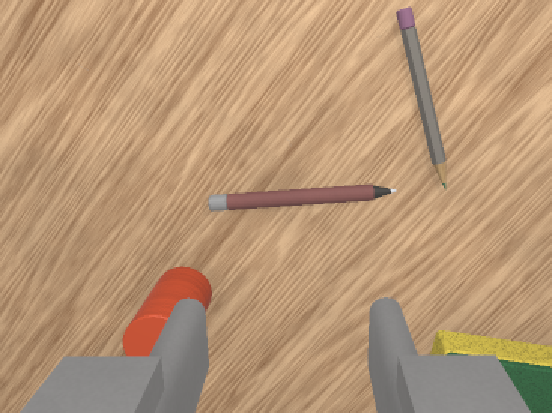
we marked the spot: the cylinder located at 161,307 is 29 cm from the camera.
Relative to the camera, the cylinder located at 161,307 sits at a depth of 29 cm.
